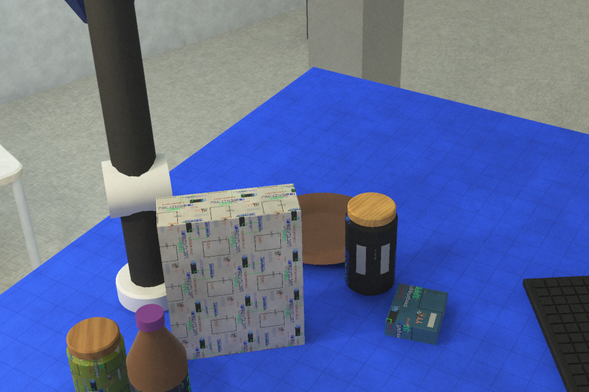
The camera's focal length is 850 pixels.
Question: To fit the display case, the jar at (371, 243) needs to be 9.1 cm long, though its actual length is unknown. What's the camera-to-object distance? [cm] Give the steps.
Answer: Physical size ≈ 15.0 cm
Opposite edges: (369, 295), (372, 193)
Size in pixels = sqrt((372 - 369)^2 + (295 - 193)^2) = 102 px
Distance from the camera = focal length * physical size / size in pixels = 850 * 15.0 / 102 = 125.0 cm
